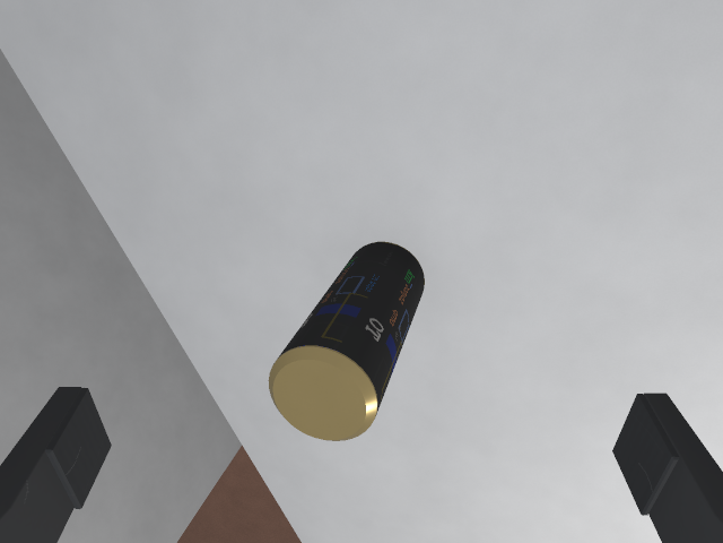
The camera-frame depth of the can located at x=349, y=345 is 23.8 cm.
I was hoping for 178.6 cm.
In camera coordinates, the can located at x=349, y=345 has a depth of 23.8 cm.
